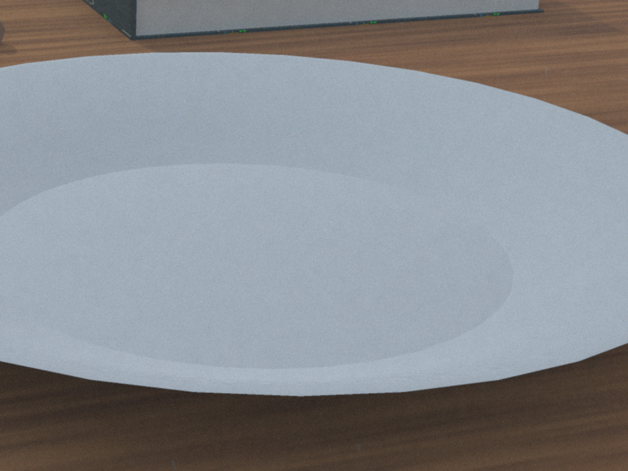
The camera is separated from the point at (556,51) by 68 cm.
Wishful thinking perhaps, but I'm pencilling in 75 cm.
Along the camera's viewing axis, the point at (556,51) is 68 cm out.
